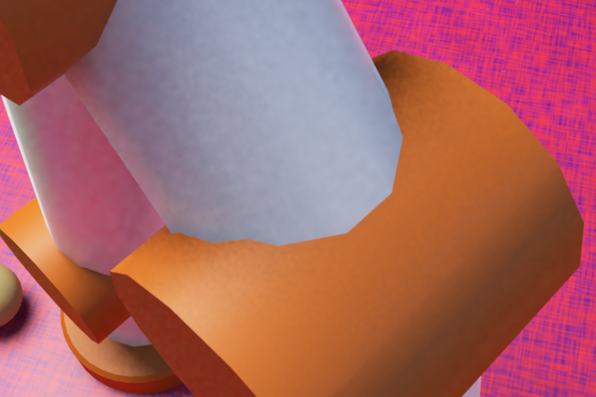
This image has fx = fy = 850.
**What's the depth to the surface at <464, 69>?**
85.7 centimeters

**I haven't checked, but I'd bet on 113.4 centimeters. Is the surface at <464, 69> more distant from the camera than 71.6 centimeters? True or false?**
true

